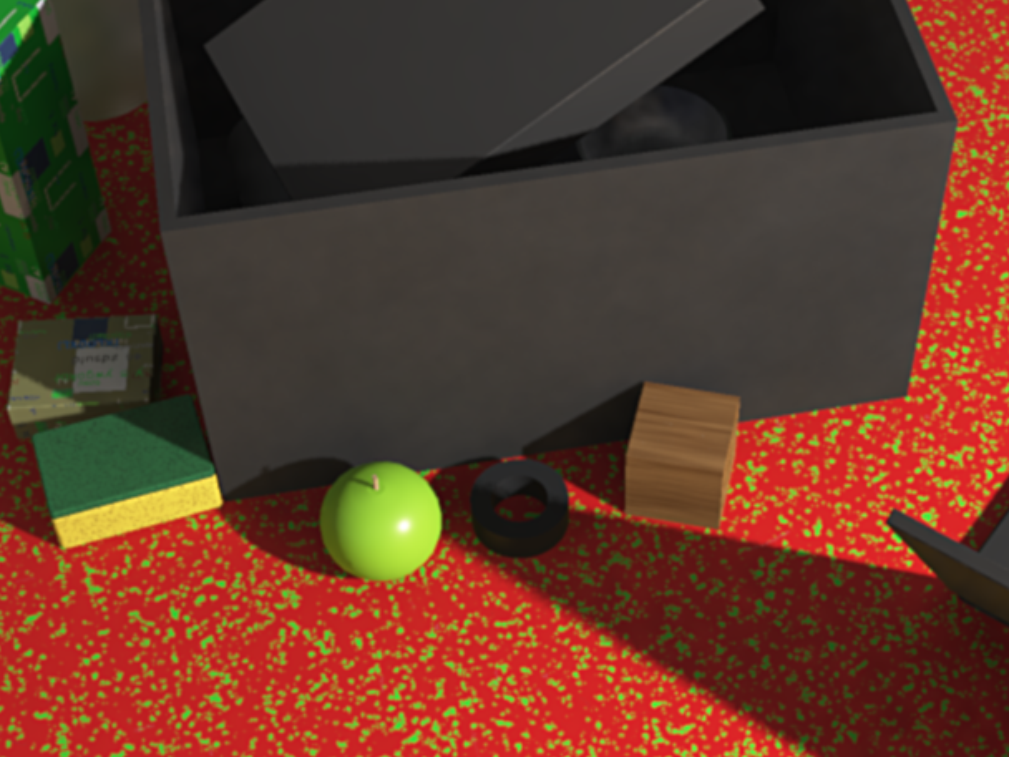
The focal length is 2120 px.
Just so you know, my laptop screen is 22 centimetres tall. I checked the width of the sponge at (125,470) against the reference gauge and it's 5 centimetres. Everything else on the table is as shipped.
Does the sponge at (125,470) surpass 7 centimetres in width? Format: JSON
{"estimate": false}
